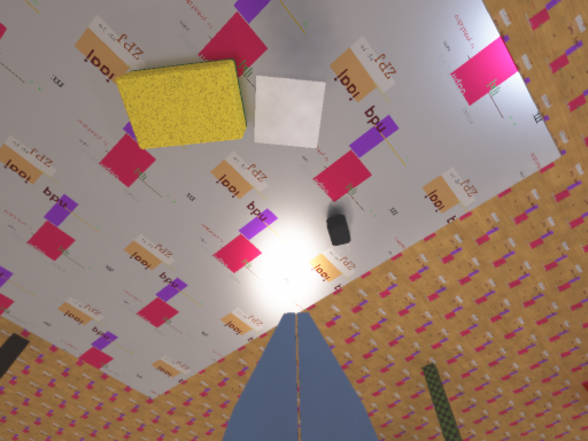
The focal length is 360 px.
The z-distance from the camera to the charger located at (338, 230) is 43.9 cm.
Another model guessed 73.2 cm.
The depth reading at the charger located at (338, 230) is 43.9 cm.
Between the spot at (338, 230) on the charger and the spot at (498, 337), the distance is 176.5 cm.
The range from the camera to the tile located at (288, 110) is 38.5 cm.
